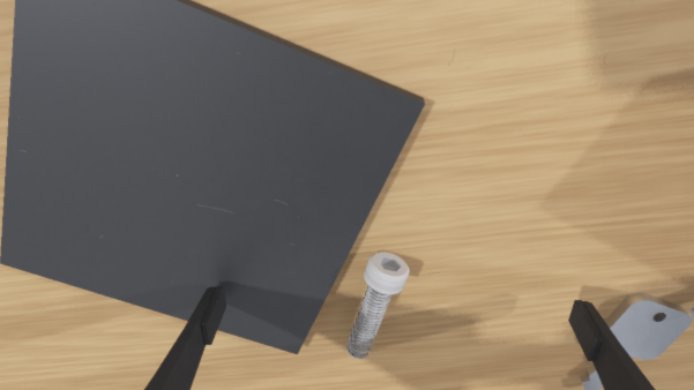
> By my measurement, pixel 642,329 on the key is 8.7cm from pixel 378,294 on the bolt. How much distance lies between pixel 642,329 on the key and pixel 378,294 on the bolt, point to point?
8.7cm.
